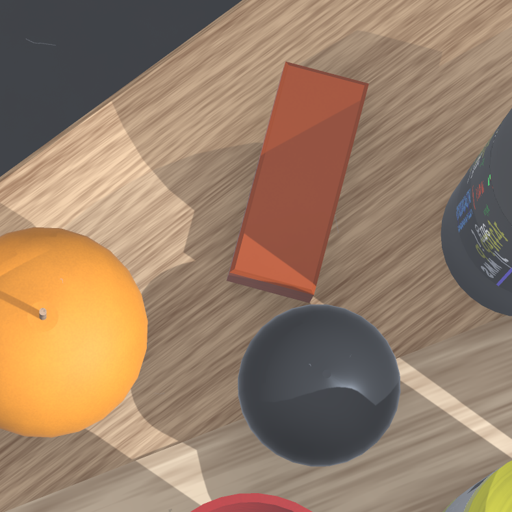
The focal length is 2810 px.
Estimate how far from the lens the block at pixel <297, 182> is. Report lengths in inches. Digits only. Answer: 39.7
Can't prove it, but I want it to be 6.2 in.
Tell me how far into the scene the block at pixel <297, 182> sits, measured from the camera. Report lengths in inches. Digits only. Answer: 39.7
